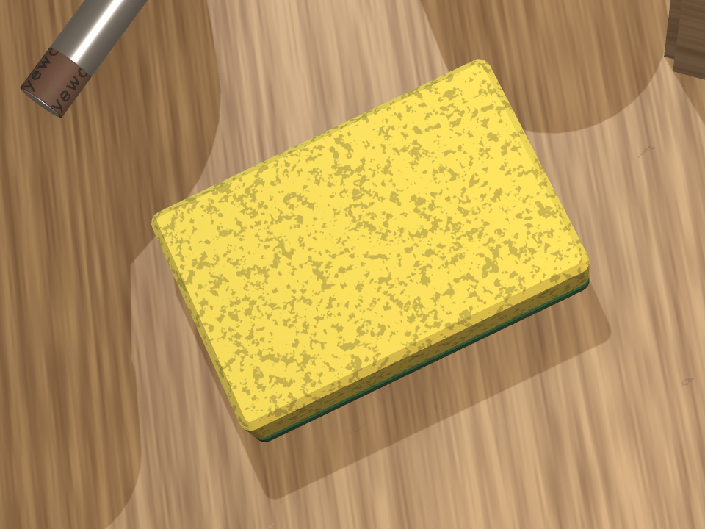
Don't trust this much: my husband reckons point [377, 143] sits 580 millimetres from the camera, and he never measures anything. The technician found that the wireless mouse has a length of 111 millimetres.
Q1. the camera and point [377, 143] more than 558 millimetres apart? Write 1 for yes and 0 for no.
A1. 0

